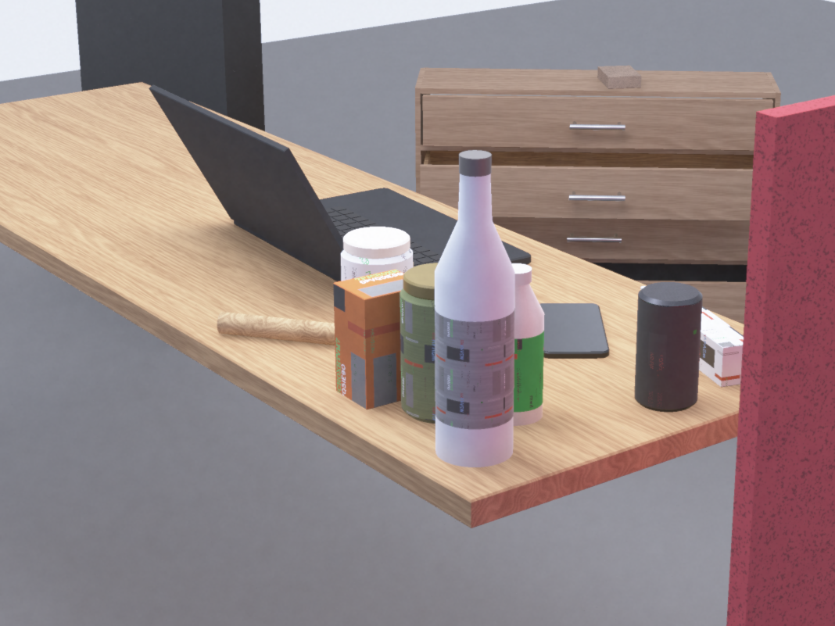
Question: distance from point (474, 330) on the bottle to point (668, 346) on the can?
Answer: 0.24 meters.

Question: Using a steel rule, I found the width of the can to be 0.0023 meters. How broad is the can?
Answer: About 0.07 meters, going by the photo. Is 0.0023 meters a typo?

